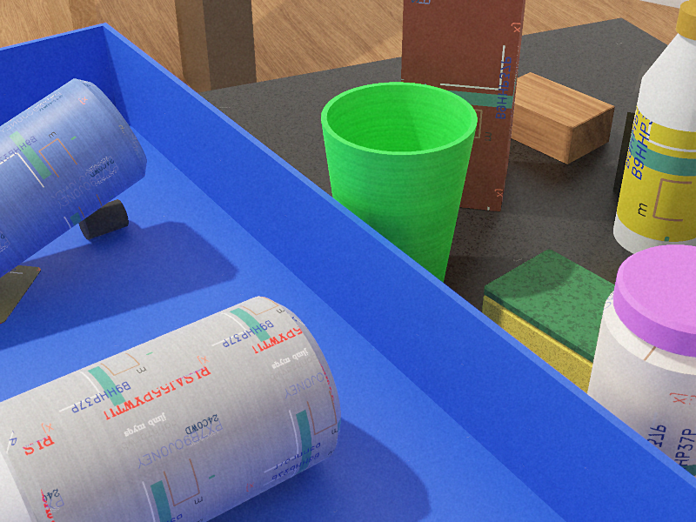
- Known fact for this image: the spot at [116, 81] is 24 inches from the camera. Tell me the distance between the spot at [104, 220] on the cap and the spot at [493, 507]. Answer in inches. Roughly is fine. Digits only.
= 10
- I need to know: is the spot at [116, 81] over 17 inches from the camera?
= Yes
